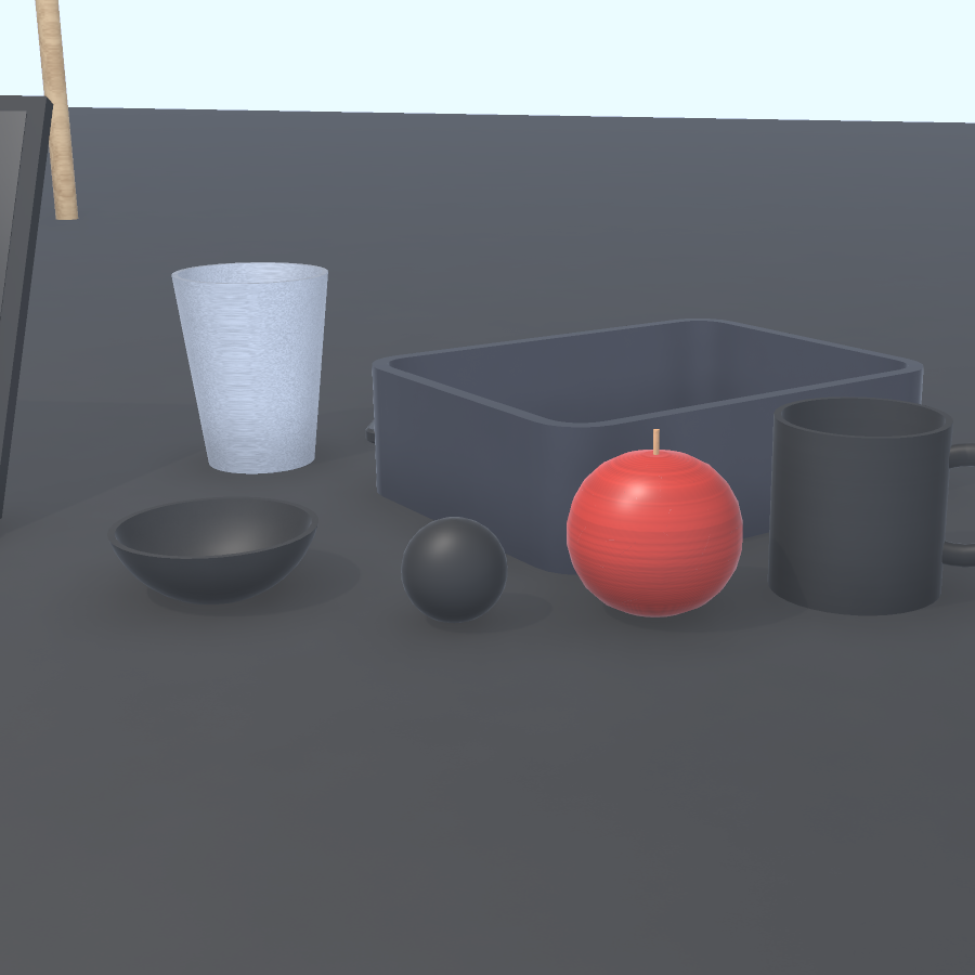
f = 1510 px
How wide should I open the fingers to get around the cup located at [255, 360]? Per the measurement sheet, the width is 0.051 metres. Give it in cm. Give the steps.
Actual size = 5.1 cm (as stated)
So the width is 5.1 cm.
